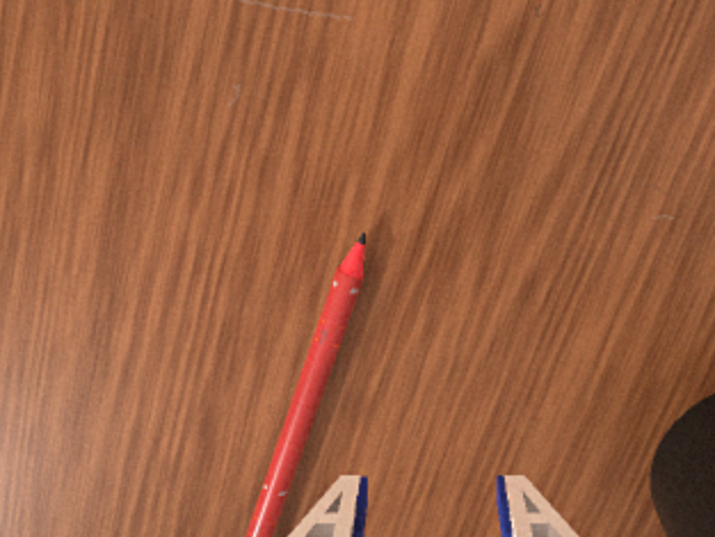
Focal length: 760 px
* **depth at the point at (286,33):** 21.5 cm
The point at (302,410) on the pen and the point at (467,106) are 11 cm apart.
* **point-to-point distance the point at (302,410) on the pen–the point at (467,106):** 11 cm
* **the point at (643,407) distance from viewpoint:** 24.8 cm
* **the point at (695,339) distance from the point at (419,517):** 11.4 cm
